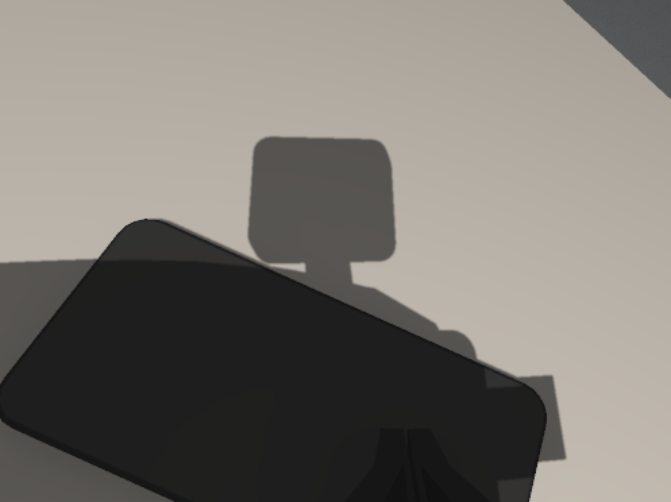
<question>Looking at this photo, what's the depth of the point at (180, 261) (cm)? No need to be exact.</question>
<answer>17 centimetres</answer>
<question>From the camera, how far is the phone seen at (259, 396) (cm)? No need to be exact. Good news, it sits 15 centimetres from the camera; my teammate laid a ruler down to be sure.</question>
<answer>15 centimetres</answer>
